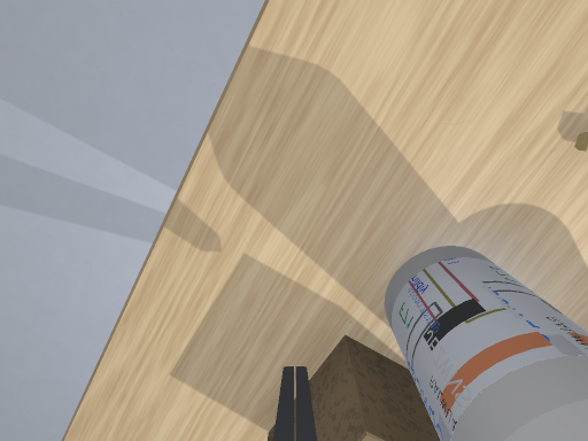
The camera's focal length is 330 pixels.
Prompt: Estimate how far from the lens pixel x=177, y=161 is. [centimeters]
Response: 107.7 cm.

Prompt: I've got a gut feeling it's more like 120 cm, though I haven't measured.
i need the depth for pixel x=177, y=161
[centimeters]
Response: 107.7 cm.

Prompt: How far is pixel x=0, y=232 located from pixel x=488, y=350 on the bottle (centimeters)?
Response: 152.7 cm.

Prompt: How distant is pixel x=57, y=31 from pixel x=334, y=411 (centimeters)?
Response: 126.3 cm.

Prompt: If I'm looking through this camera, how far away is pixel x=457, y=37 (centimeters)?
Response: 14.1 cm.

